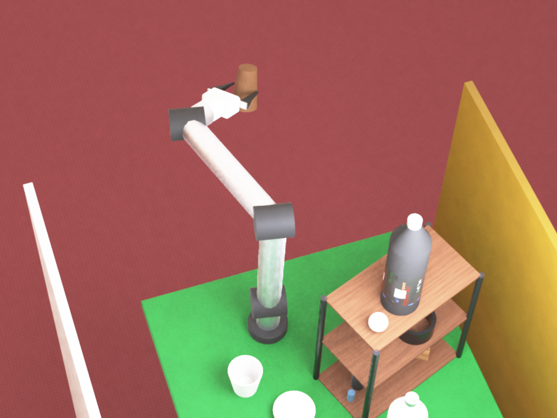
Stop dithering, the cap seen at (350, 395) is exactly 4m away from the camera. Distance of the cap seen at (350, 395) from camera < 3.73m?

No.

